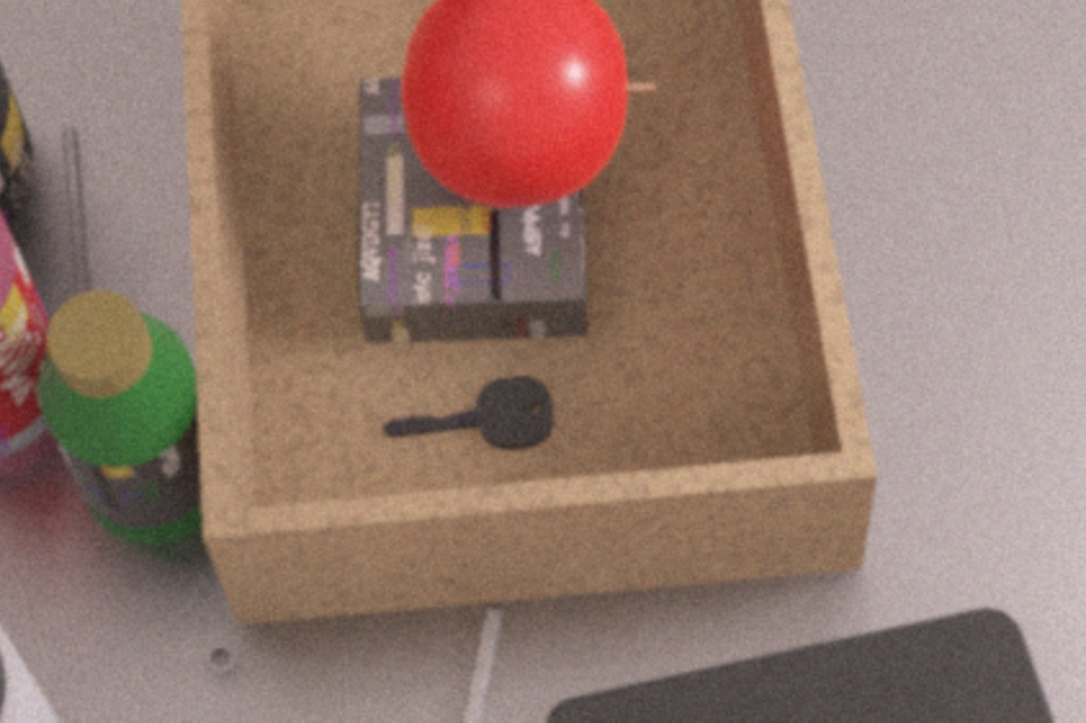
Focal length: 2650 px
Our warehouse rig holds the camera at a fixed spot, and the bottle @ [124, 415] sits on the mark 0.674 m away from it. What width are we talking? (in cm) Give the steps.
Distance from the camera = 67.4 cm (given)
Edge pixels: (48, 421), (197, 414)
Size in pixels = sqrt((197 - 48)^2 + (421 - 414)^2) = 149 px
Physical size = distance from the camera * size in pixels / focal length = 67.4 * 149 / 2650 = 3.8 cm
